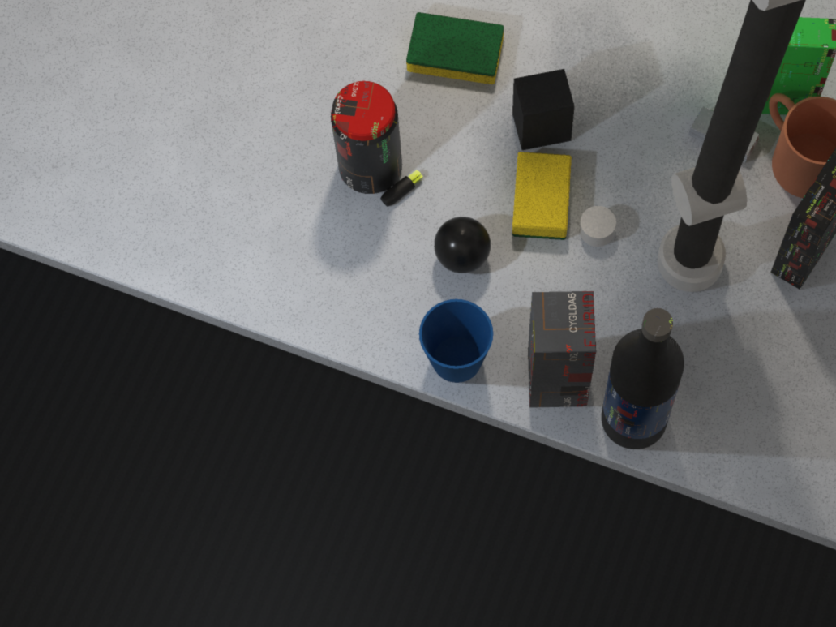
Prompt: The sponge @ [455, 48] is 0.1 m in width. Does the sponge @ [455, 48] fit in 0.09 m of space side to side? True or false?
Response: False.

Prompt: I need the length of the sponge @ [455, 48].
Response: 0.14 m.

